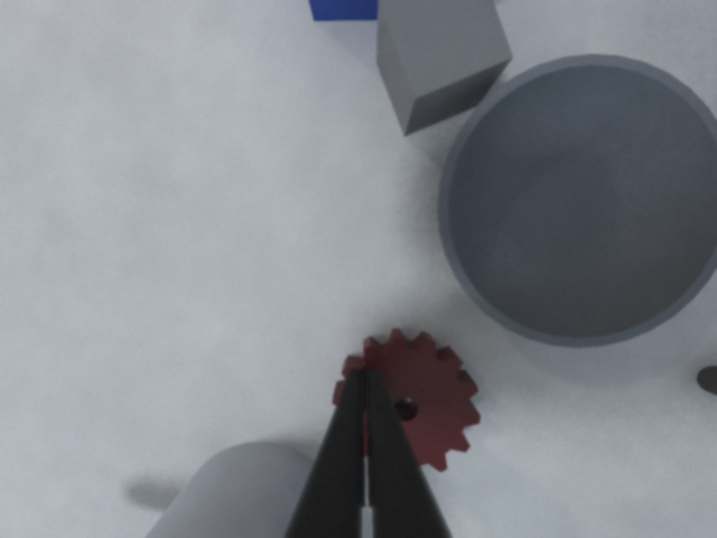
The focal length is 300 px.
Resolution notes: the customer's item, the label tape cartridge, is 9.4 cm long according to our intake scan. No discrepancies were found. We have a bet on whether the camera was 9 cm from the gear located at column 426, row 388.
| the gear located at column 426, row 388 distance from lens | 10 cm. |
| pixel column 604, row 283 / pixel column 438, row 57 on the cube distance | 9 cm. |
